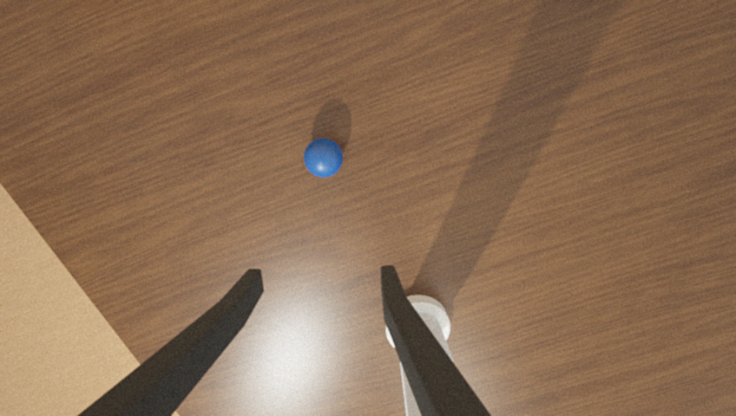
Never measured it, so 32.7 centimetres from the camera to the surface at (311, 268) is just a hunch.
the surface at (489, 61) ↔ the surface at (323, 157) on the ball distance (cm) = 21.3
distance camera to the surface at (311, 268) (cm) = 42.8
